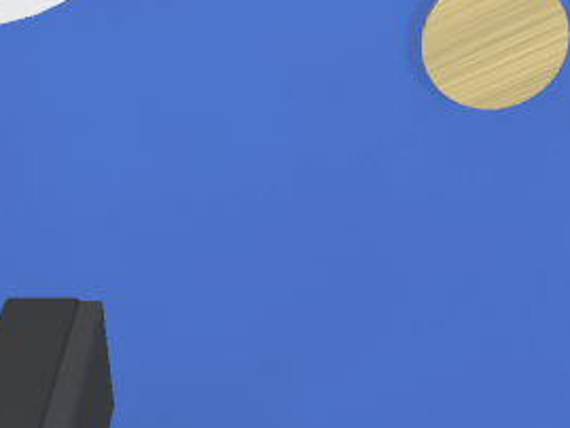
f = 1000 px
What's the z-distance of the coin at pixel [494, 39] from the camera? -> Its depth is about 6.9 in.
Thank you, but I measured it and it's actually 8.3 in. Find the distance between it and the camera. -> That's 8.3 in.
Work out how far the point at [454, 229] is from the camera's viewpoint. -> It's 9.3 in away.
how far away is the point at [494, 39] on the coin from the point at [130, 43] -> Straight line: 3.1 in.
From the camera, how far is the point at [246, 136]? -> It's 8.9 in away.
